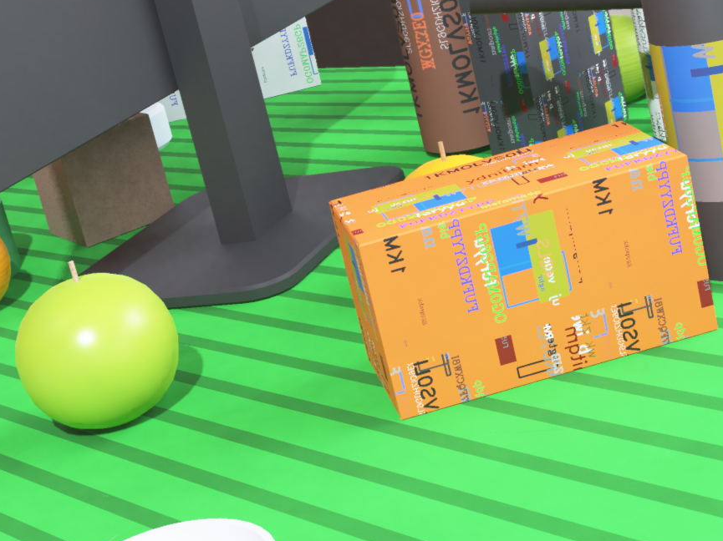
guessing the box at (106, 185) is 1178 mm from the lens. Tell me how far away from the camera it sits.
1068 mm

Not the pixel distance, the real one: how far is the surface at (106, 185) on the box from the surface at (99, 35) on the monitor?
221 mm

